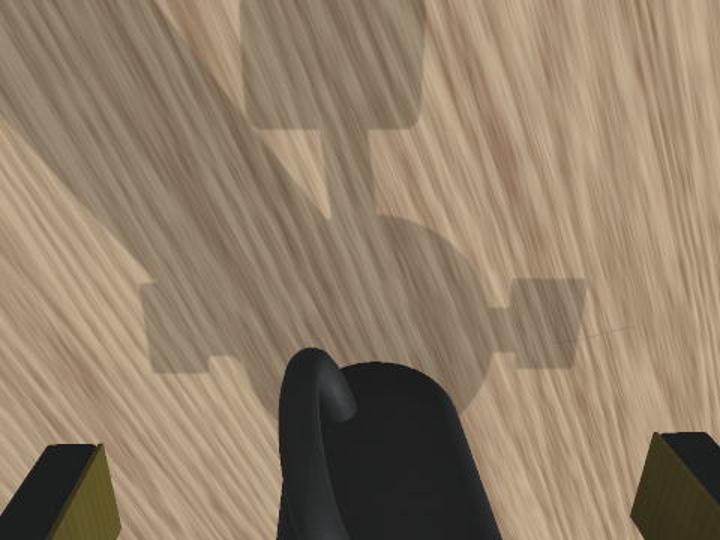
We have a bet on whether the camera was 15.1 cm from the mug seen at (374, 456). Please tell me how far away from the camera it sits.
15.8 cm

